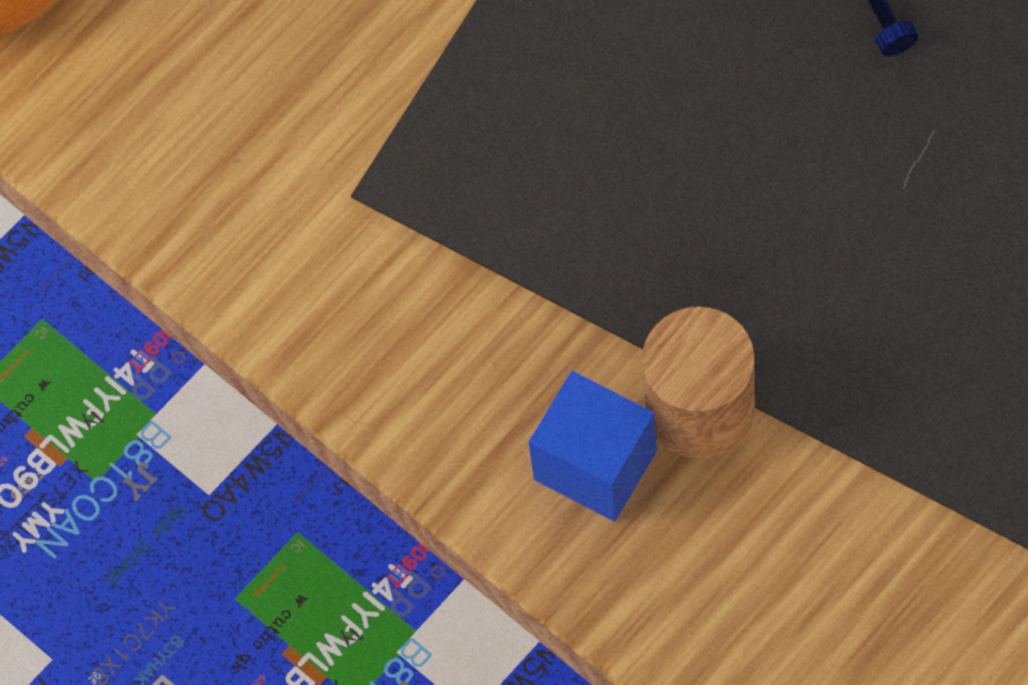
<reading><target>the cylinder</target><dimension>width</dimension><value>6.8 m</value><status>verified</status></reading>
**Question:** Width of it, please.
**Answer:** About 0.04 m, going by the photo. Is 6.8 m a typo?

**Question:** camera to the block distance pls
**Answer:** 1.54 m

